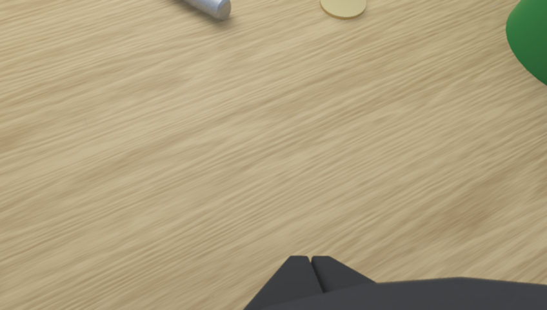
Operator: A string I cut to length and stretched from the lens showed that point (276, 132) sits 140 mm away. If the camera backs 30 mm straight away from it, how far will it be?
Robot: 170 mm
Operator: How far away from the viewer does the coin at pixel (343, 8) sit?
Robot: around 173 mm
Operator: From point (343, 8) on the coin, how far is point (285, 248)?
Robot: around 133 mm
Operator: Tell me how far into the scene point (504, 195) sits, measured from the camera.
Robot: around 128 mm
